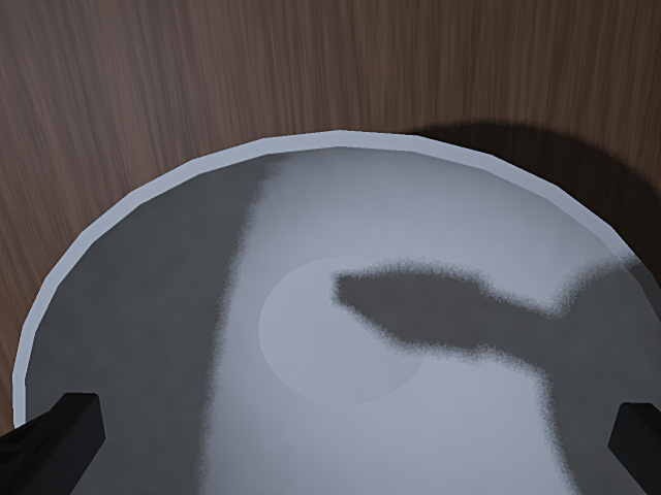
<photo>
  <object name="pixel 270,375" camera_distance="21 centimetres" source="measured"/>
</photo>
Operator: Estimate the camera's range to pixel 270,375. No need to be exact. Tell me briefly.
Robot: That's 21 centimetres.
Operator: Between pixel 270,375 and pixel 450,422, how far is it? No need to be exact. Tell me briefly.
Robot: Straight line: 9 centimetres.
